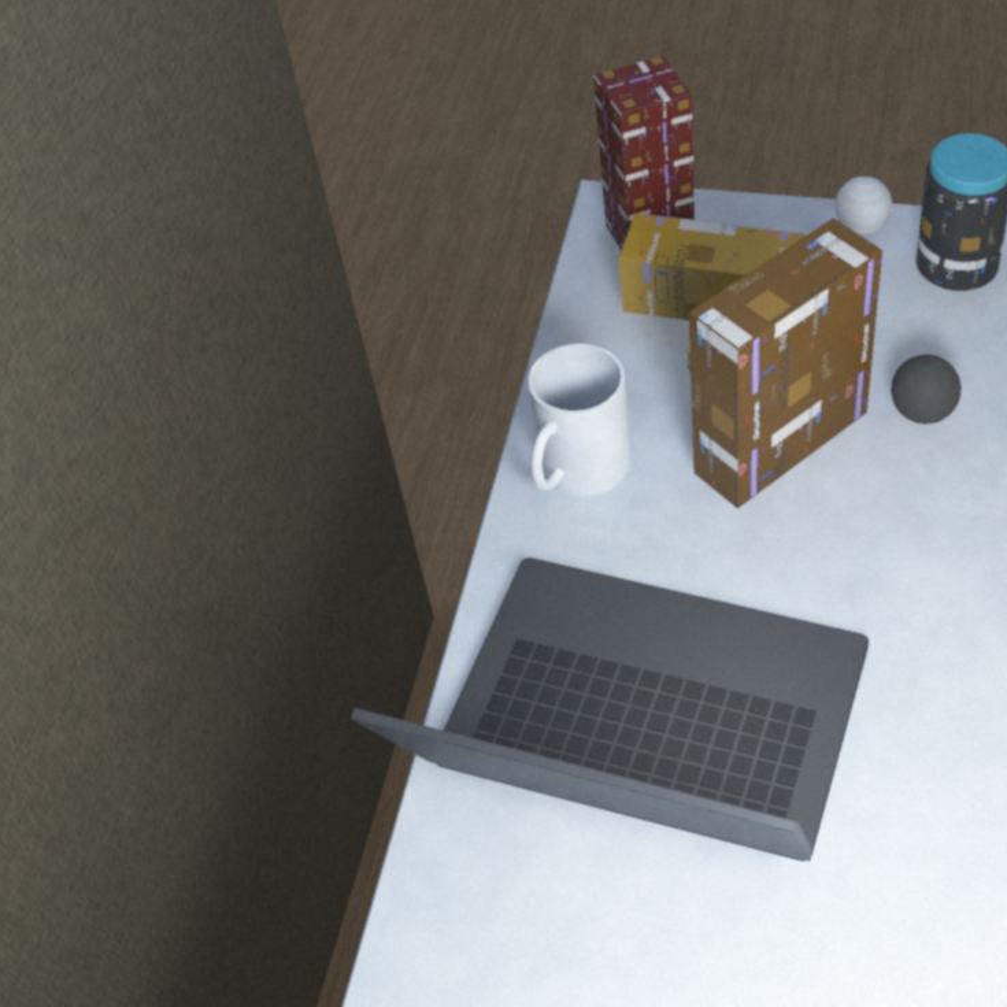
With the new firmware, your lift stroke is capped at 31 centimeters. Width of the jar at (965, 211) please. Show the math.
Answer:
Distance from the camera ≈ 155.0 cm
Edges: (923, 205), (1005, 219)
Span in the image = sqrt((1005 - 923)^2 + (219 - 205)^2) = 83 px
Focal length ≈ 1560 px
Physical span = distance from the camera * span in the image / focal length = 155.0 * 83 / 1560 = 8.2 cm
